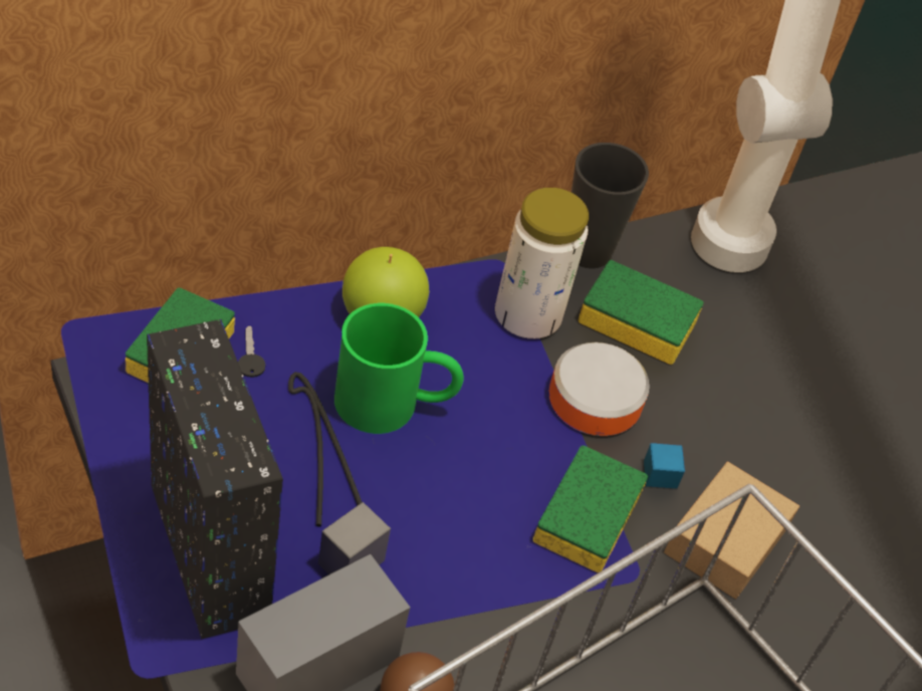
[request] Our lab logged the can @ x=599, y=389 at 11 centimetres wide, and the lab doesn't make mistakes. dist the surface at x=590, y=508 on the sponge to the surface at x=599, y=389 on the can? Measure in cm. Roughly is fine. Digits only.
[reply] 16
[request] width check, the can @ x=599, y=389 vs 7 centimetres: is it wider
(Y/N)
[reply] Y
